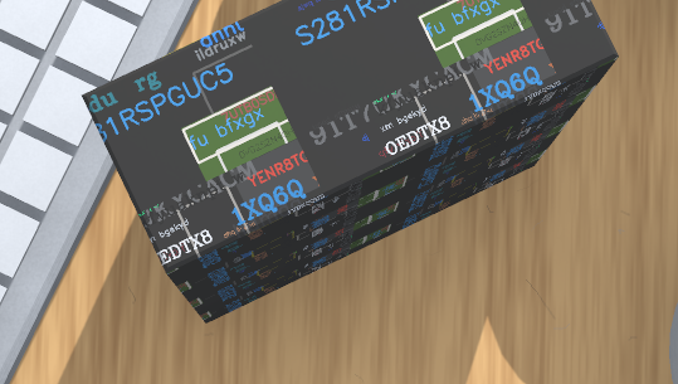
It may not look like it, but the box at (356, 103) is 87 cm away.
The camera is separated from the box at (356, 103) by 87 cm.
